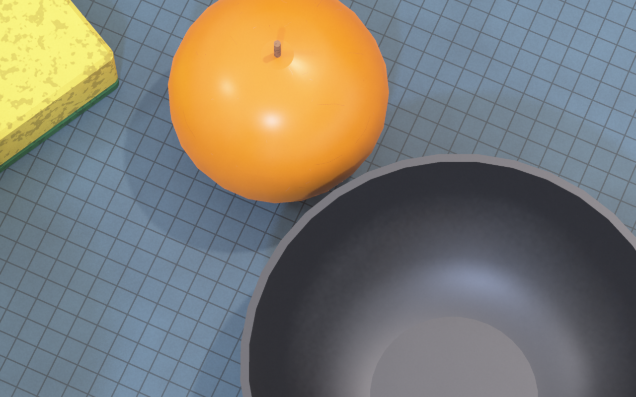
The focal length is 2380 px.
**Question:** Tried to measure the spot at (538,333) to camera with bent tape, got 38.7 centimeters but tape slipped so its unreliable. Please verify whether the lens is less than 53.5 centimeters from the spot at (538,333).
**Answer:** no

